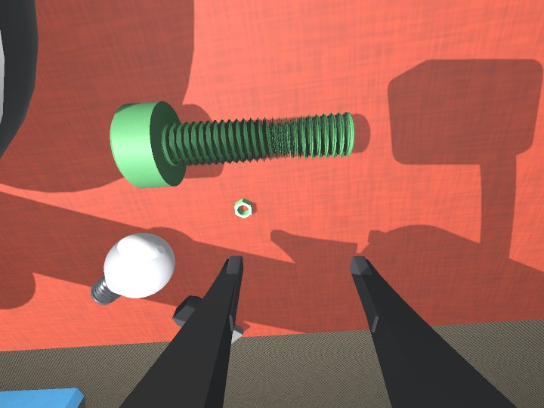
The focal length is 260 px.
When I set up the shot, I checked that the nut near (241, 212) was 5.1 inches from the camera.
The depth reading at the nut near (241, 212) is 5.1 inches.
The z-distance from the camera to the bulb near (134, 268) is 4.5 inches.
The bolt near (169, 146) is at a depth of 3.6 inches.
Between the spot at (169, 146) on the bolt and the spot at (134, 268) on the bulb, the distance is 2.3 inches.
